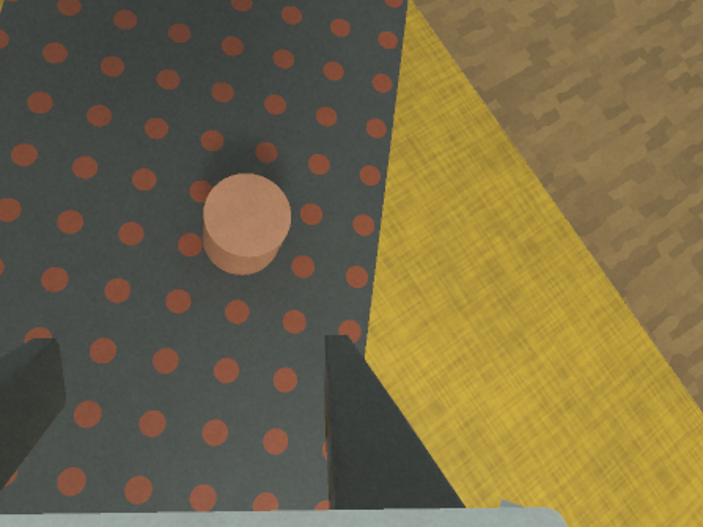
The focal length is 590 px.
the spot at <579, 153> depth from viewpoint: 130.8 cm
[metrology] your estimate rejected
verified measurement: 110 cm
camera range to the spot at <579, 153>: 110 cm
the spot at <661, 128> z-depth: 116.2 cm
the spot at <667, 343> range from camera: 105.3 cm
